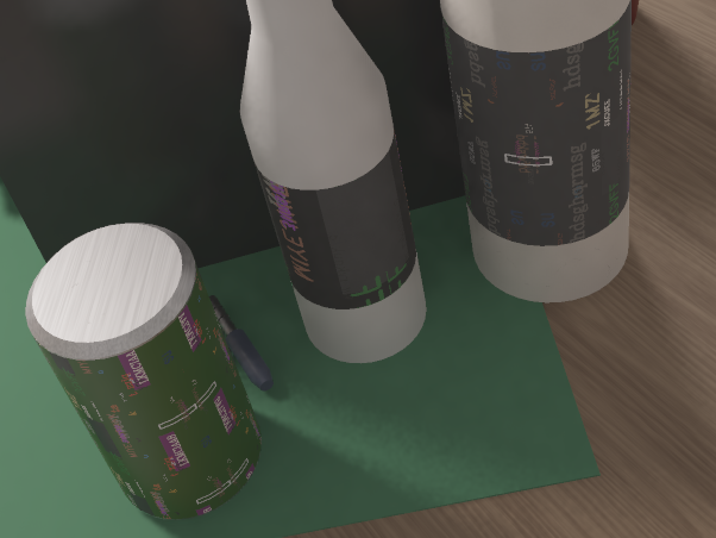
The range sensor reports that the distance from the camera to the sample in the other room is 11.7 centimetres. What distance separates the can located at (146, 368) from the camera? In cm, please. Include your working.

True size ≈ 6.2 cm
Endpoints: (76, 409), (223, 335)
Size in pixels = √((223 - 76)² + (409 - 335)²) = 165 px
Focal length ≈ 1080 px
Depth = focal length · true size / size in pixels = 1080 · 6.2 / 165 = 40.6 cm
